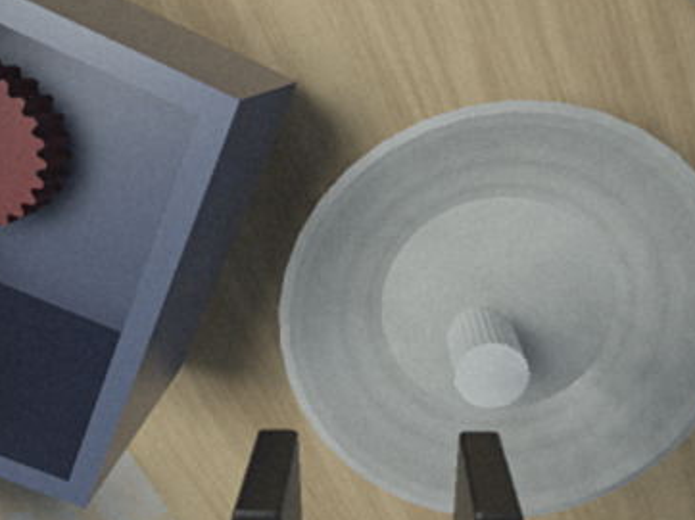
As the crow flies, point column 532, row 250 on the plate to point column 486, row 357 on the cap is 40 mm.
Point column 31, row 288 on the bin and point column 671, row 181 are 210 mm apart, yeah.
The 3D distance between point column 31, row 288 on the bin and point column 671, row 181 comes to 210 mm.
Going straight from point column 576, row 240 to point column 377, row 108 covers 78 mm.
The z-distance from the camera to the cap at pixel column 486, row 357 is 176 mm.
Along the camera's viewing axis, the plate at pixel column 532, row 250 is 191 mm out.
